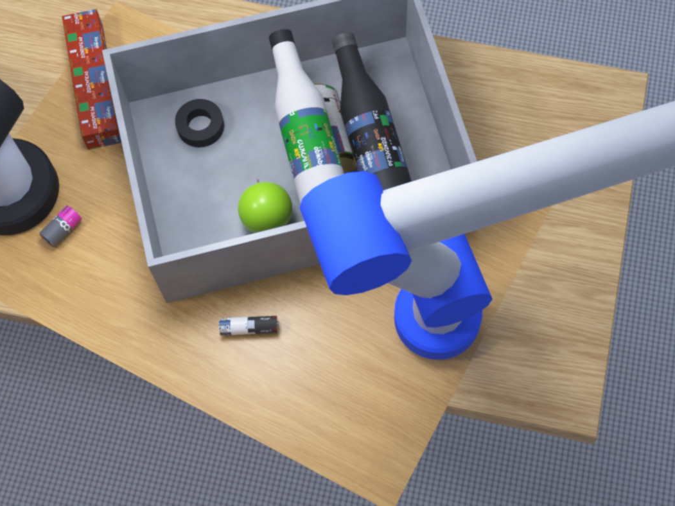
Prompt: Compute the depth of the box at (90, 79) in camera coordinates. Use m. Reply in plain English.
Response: Measured from the camera, the box at (90, 79) is 1.46 m away.

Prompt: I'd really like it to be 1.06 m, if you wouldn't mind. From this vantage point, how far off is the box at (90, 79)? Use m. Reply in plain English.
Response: The distance from the camera to the box at (90, 79) is 1.46 m.

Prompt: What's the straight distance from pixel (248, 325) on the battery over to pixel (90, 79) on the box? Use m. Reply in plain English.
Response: The 3D distance between pixel (248, 325) on the battery and pixel (90, 79) on the box comes to 0.4 m.

